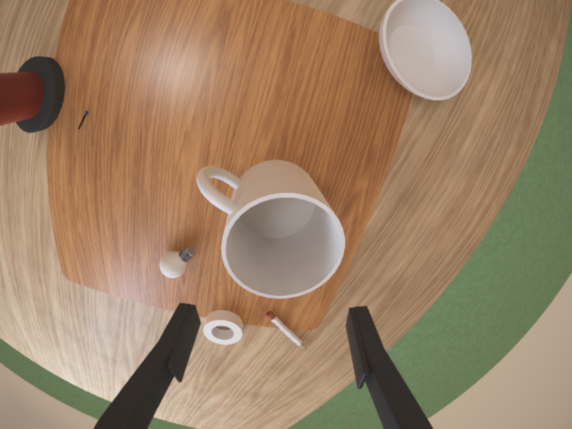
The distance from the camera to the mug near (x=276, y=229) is 28.3 centimeters.
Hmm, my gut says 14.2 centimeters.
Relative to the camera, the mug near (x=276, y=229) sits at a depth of 28.3 centimeters.
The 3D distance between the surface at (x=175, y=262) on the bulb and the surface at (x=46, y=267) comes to 25.6 centimeters.
